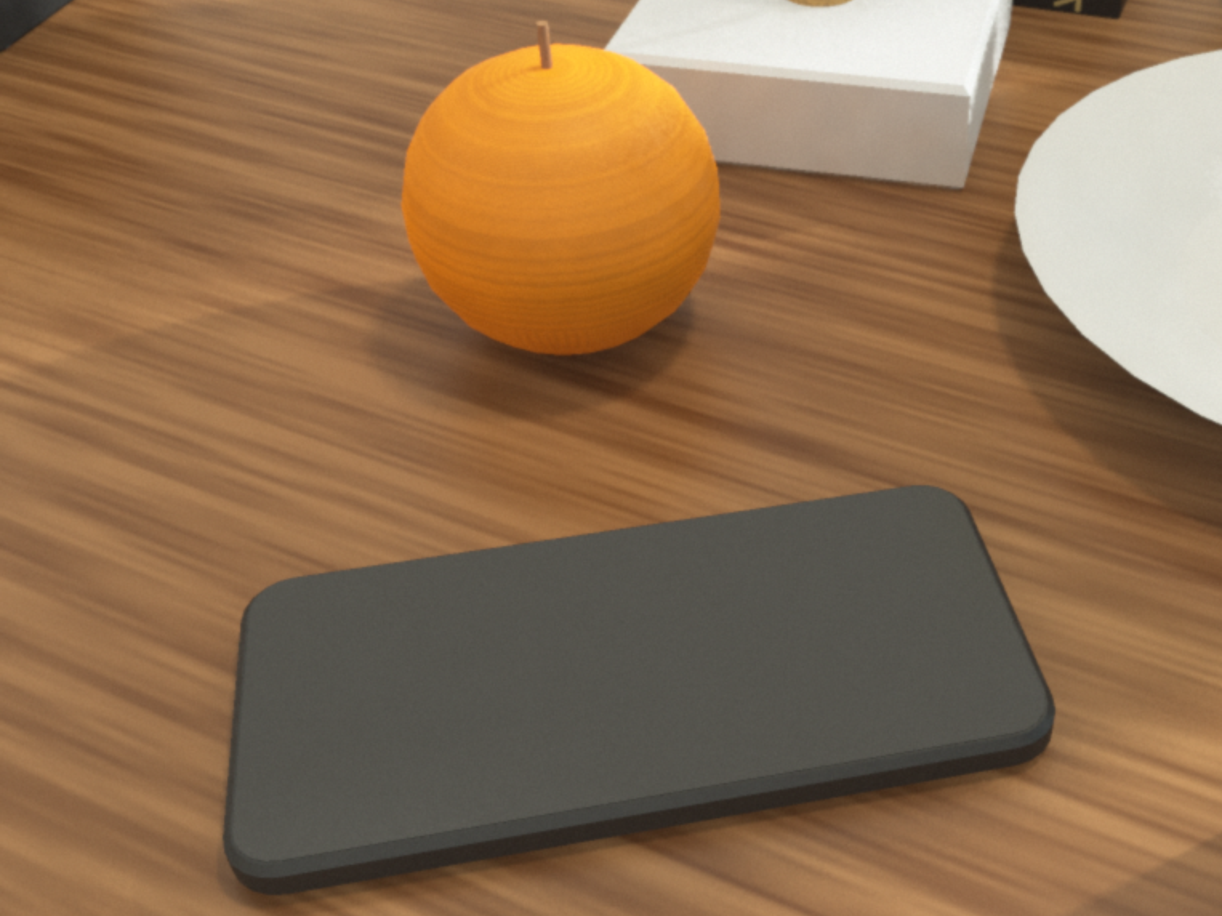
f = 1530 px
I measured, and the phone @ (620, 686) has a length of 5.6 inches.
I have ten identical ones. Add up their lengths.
That would be 56 inches.
